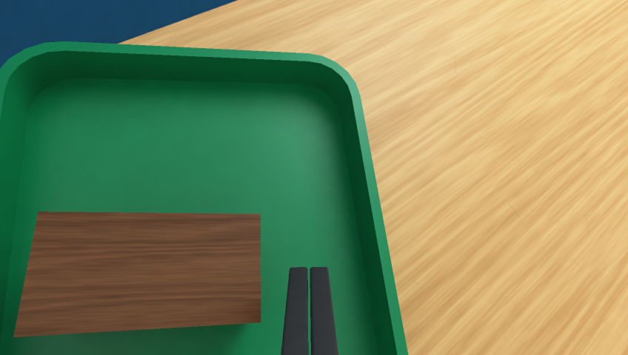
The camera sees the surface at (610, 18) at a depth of 14.1 inches.
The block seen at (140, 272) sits 5.4 inches from the camera.
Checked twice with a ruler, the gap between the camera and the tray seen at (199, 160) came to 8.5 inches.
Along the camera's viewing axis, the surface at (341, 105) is 9.5 inches out.
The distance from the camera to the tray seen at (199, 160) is 8.5 inches.
